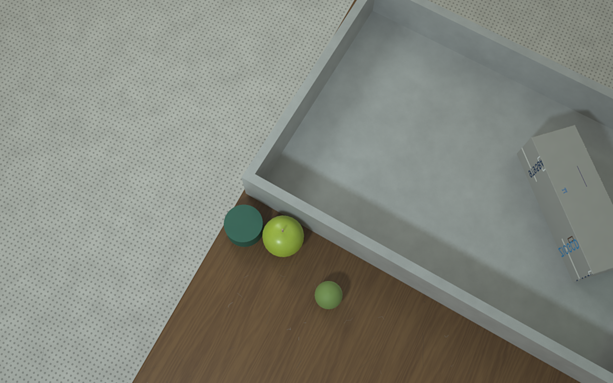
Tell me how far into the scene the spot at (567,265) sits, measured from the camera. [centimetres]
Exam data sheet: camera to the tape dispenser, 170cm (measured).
91.7 centimetres
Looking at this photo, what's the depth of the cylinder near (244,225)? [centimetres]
91.1 centimetres
